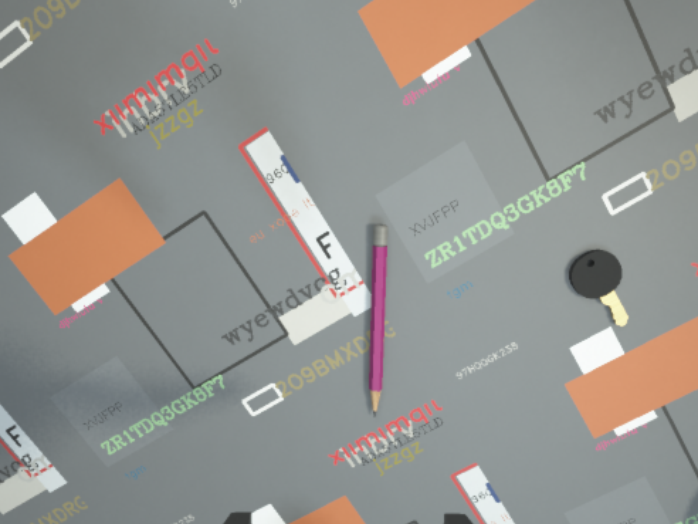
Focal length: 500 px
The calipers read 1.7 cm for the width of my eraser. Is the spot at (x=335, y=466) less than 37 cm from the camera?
Yep.

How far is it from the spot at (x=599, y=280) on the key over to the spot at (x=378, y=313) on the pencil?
Approx. 11.4 cm.

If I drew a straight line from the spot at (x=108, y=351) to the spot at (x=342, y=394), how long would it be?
Approx. 13.4 cm.

